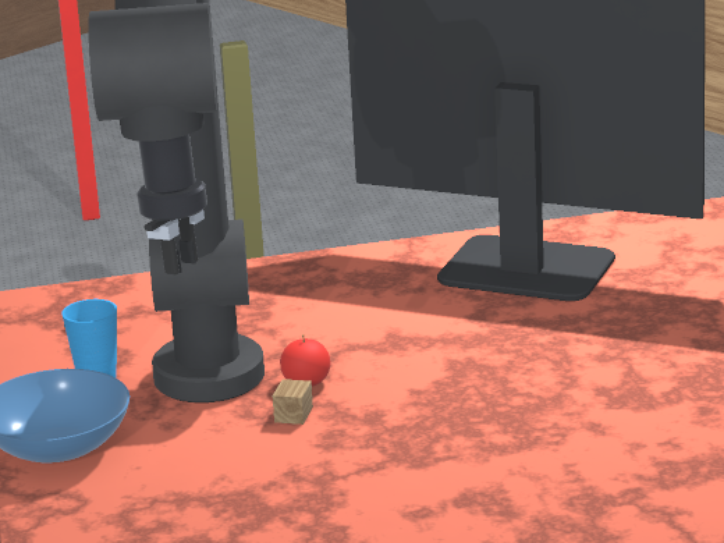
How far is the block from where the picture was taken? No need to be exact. 272 centimeters.
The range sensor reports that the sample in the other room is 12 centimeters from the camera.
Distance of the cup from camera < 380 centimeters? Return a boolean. True
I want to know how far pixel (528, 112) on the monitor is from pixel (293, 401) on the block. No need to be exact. 55 centimeters.
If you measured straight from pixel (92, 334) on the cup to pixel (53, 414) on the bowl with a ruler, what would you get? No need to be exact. 12 centimeters.
